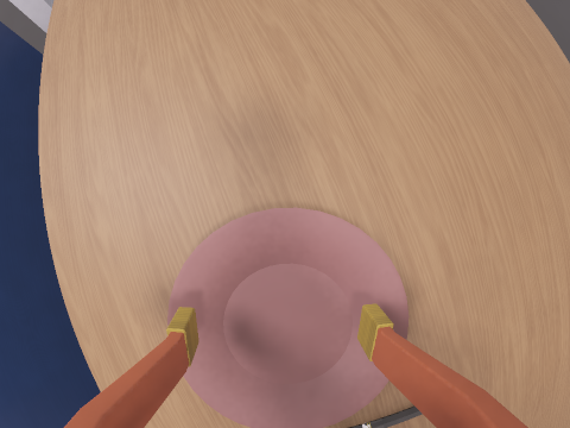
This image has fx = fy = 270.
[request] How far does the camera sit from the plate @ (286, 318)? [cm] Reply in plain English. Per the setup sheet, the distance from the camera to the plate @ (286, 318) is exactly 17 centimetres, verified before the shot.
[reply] The depth is 17 centimetres.
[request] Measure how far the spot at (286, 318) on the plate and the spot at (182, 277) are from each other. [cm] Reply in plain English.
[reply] Straight line: 7.2 centimetres.
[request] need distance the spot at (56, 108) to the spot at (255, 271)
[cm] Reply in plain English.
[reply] It comes to 26.2 centimetres.
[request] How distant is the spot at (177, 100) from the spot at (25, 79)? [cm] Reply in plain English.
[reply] Straight line: 80.9 centimetres.
